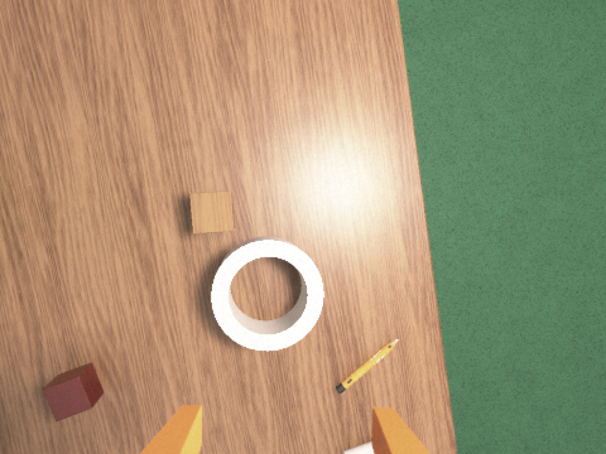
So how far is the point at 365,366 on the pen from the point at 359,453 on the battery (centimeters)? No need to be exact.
I get 10cm.
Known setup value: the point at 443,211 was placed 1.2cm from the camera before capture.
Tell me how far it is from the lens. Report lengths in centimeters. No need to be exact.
I think there's been a mix-up: it looks like 112cm, not 1.2cm.
